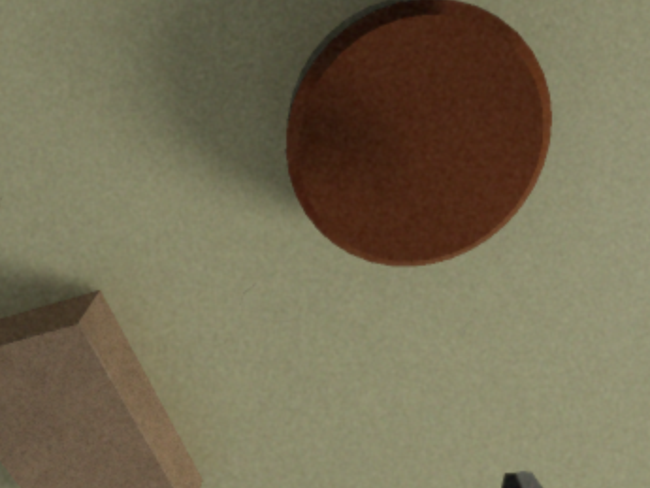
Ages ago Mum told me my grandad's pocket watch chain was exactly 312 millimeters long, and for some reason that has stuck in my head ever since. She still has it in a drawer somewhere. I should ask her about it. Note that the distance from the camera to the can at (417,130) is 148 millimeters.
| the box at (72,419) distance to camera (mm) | 186 |
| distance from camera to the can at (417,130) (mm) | 148 |
